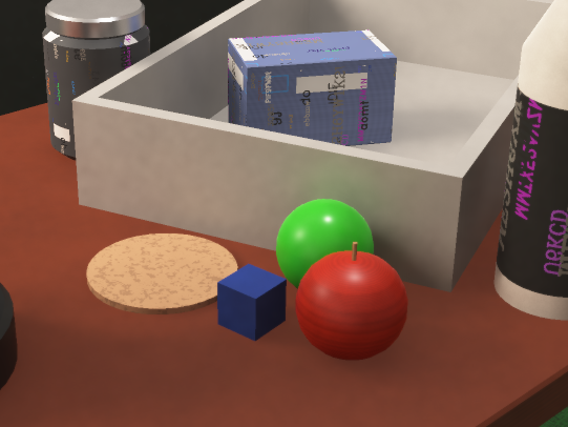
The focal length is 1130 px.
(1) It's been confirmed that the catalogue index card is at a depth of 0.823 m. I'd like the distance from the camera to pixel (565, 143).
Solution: Somewhere near 0.598 m.
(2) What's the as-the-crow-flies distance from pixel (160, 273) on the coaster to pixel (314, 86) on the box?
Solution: Roughly 0.218 m in a straight line.
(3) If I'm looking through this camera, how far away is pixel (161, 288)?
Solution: Maybe 0.659 m.
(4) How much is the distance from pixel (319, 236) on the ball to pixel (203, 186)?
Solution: It's about 0.114 m.
